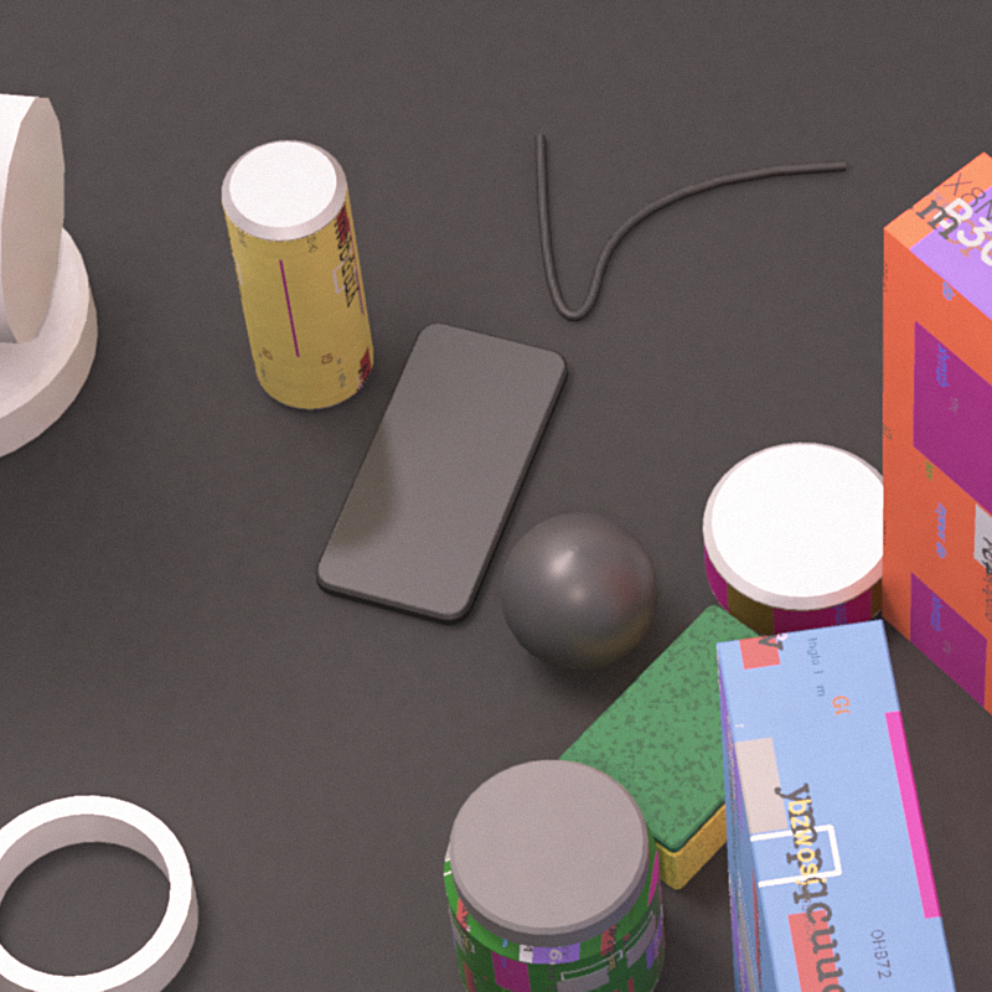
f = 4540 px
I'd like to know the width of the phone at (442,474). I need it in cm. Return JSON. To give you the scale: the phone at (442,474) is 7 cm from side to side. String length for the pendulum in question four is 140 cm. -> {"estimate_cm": 7}
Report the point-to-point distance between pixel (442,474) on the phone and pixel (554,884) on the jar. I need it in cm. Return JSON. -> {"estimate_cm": 27}
